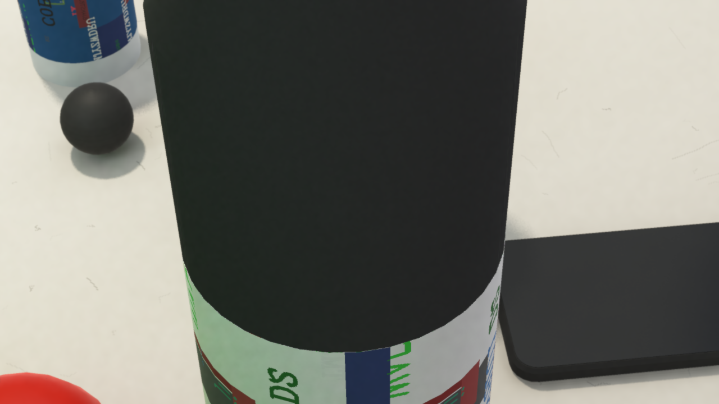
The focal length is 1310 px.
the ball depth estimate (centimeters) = 58.4
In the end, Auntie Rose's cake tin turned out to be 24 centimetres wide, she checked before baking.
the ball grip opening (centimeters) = 3.2
